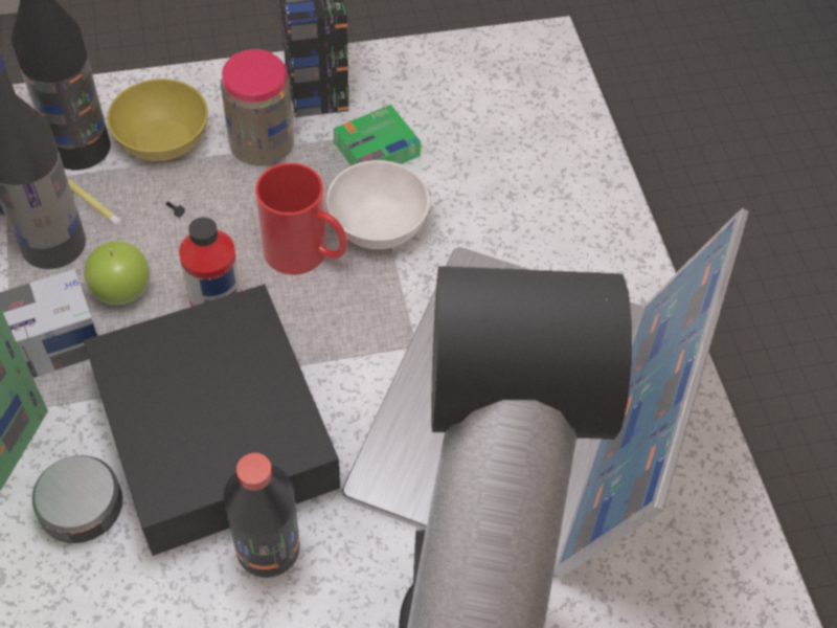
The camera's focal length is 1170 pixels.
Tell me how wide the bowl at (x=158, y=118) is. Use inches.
4.7
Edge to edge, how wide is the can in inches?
3.3
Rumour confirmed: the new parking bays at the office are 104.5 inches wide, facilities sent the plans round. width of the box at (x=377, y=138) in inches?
3.5
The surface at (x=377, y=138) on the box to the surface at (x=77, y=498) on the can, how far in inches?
22.5
